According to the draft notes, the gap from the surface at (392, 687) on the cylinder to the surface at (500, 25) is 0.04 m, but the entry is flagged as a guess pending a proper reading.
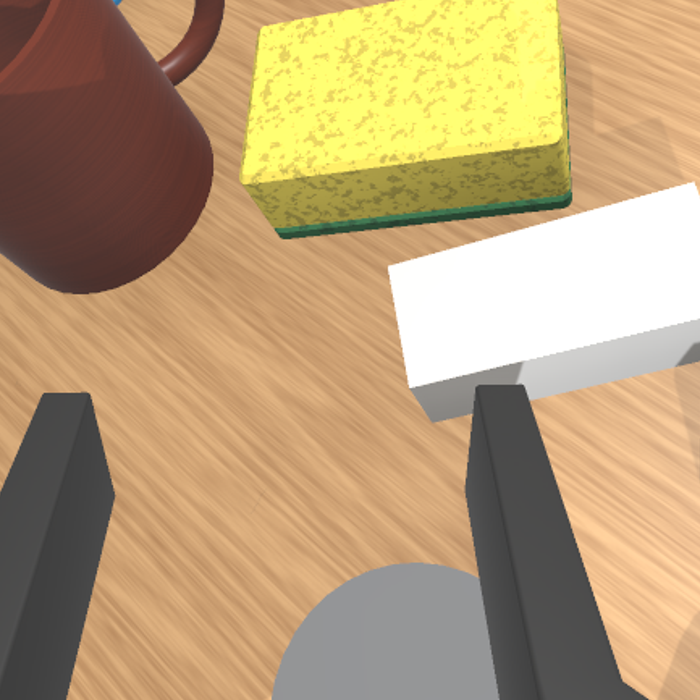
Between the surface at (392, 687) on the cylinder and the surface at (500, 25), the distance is 0.18 m.
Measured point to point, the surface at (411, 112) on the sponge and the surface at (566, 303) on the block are 0.07 m apart.
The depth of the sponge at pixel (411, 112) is 0.25 m.
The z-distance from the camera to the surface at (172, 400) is 0.28 m.
